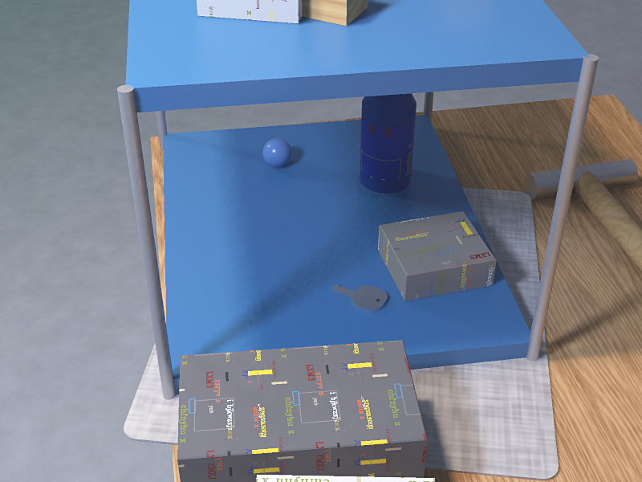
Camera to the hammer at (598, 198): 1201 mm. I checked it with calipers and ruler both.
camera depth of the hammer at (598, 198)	1201 mm
